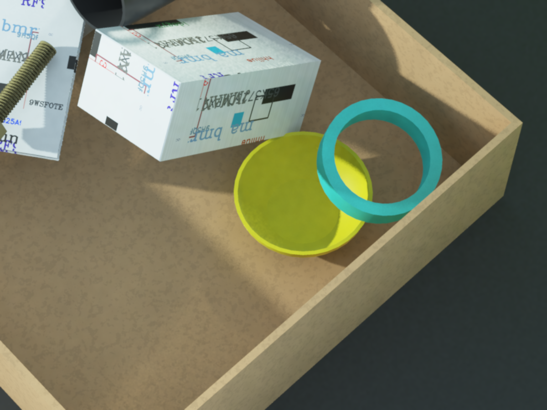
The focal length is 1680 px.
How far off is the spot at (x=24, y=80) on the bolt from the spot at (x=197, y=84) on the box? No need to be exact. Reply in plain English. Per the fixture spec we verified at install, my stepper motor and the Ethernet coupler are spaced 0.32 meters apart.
It comes to 0.15 meters.
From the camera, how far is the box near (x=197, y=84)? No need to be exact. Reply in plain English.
The box near (x=197, y=84) sits about 1.22 meters away.
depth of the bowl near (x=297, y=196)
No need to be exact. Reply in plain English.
Roughly 1.35 meters.
